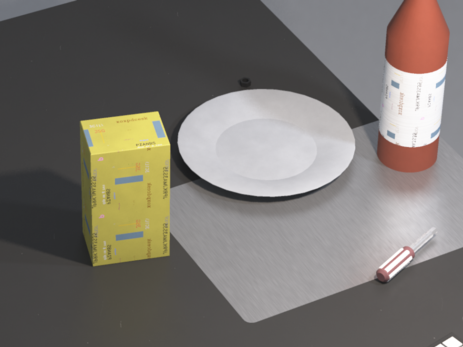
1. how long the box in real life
About 18 centimeters.
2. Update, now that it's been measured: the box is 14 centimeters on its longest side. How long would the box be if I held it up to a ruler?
14 centimeters.
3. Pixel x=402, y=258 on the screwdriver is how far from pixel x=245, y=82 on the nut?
About 33 centimeters.
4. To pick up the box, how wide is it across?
About 8 centimeters.
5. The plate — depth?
About 219 centimeters.
